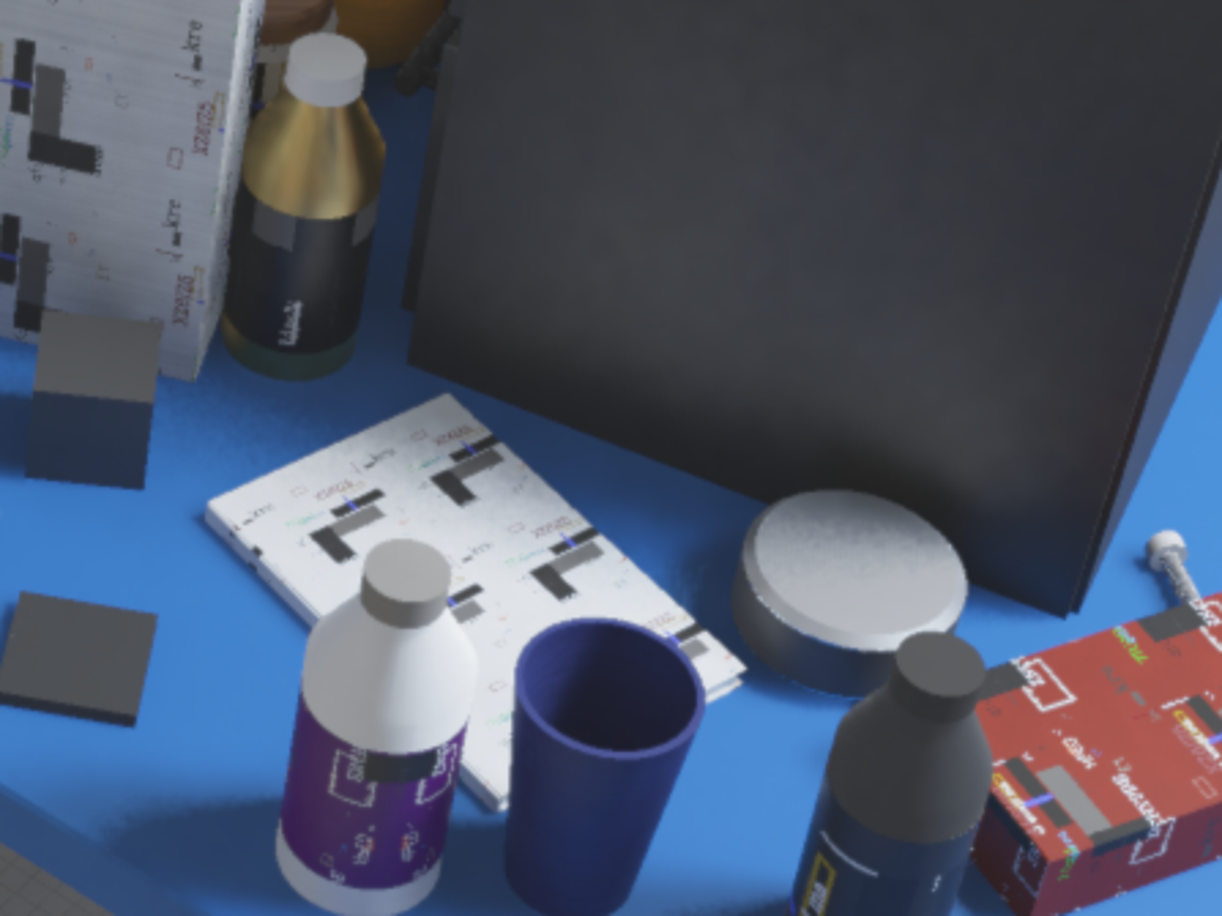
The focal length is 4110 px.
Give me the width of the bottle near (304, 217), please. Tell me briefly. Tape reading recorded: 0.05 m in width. 0.05 m
